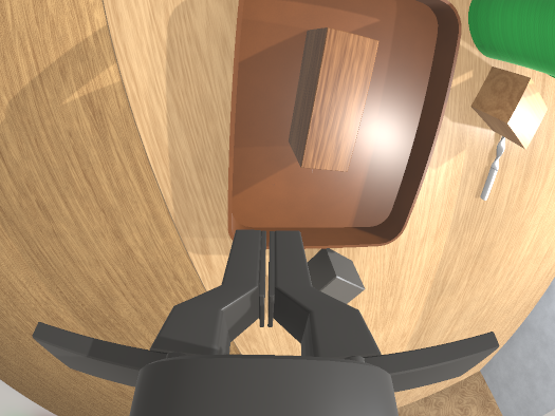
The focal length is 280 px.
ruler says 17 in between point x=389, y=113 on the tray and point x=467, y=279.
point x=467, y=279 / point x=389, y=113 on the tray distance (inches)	17
